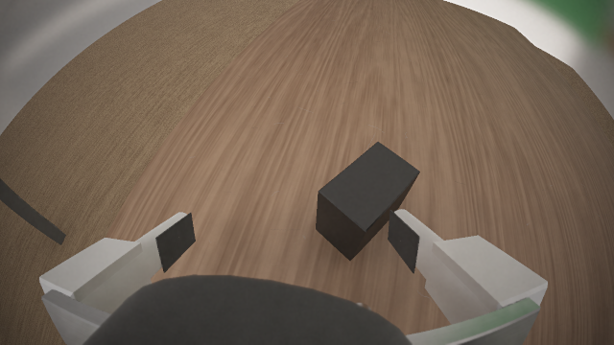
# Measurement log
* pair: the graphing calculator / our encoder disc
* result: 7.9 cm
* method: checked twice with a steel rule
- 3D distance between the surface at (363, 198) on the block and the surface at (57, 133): 249.6 cm
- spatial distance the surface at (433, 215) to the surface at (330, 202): 10.7 cm
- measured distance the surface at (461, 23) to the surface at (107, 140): 188.9 cm
